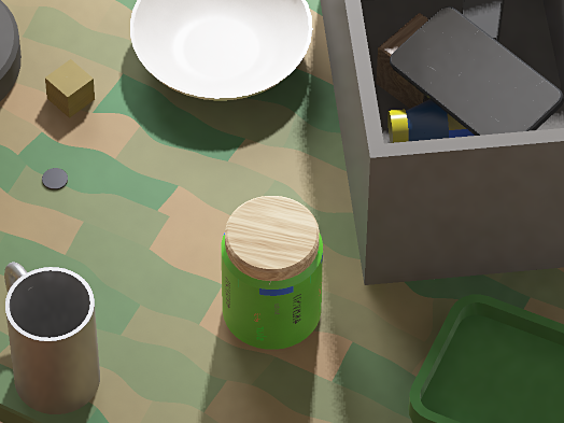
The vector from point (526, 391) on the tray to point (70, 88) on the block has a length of 0.46 m.
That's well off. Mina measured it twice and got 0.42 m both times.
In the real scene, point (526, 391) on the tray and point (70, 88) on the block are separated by 0.42 m, point to point.
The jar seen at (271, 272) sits 2.11 m from the camera.
